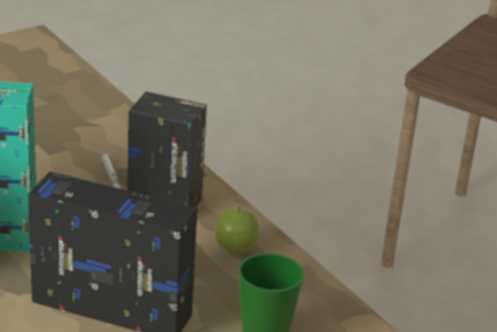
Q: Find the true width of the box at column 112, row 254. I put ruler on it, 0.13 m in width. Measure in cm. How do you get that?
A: Actual size ~ 13.0 cm (your figure)
No estimate is needed, so the answer is 13.0 cm.
